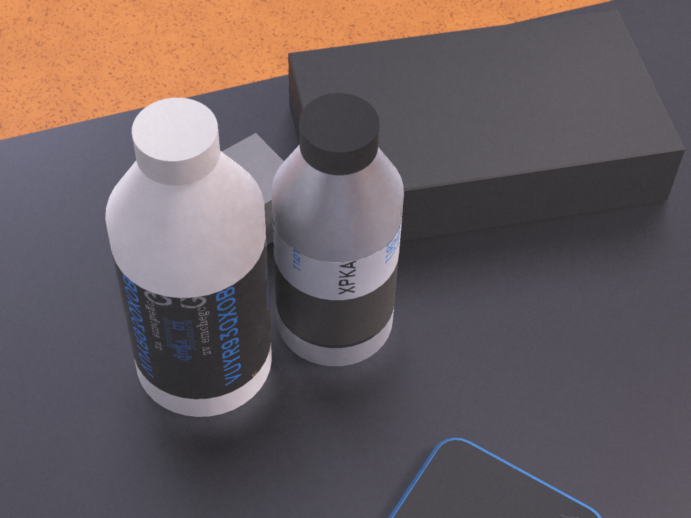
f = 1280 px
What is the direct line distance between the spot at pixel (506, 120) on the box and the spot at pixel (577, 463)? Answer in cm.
16.6 centimeters
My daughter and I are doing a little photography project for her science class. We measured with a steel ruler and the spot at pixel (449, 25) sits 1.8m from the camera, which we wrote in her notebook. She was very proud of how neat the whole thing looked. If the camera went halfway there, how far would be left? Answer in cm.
It works out to 90 centimeters.
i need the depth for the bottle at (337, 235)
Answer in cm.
The camera is 50 centimeters from the bottle at (337, 235).
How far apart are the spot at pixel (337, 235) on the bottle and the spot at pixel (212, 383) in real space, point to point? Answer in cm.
It comes to 8.9 centimeters.
